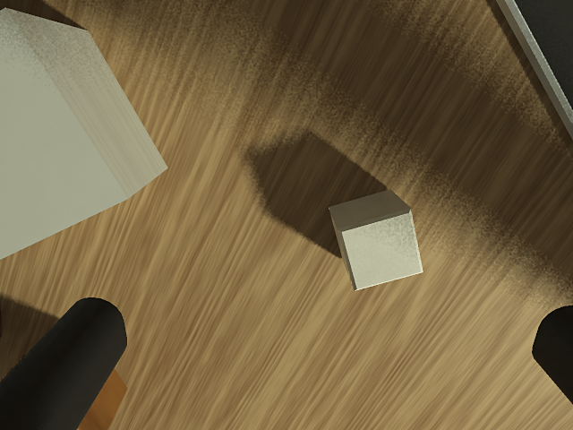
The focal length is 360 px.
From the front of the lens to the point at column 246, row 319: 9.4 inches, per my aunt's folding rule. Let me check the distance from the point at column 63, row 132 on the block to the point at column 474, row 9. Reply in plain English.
Straight line: 7.7 inches.

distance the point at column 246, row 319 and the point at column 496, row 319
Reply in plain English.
It comes to 6.5 inches.

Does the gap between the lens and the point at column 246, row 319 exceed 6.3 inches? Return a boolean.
true

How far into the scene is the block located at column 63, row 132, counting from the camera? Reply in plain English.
It's 5.5 inches away.

